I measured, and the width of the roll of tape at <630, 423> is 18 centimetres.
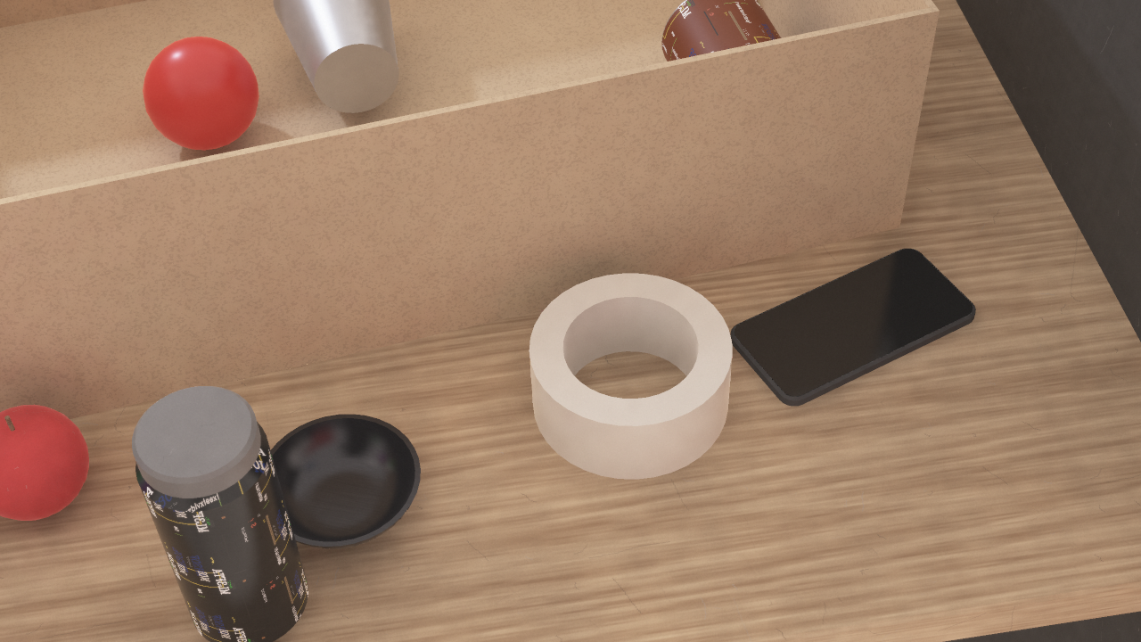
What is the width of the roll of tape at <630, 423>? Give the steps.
Real span ≈ 18.0 cm (your figure)
There's nothing to calculate: the width is 18.0 cm.
